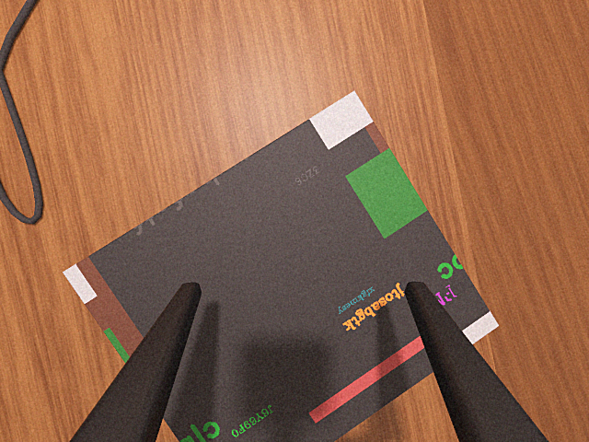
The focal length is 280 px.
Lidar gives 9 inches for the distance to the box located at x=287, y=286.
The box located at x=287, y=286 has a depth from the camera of 9 inches.
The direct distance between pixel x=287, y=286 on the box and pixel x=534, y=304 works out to 11 inches.
